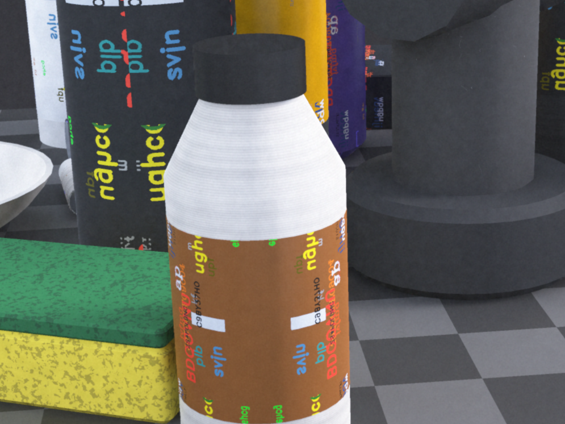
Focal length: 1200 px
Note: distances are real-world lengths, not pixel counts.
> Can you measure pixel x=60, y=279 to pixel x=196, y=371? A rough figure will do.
About 0.08 meters.
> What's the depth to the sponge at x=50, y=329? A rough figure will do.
0.36 meters, roughly.
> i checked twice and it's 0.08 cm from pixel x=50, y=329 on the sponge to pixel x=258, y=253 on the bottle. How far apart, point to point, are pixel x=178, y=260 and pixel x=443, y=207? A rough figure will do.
I get 0.14 meters.
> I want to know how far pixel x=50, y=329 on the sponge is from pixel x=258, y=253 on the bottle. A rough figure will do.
I think there's been a mix-up: it looks like 0.08 meters, not 0.08 cm.
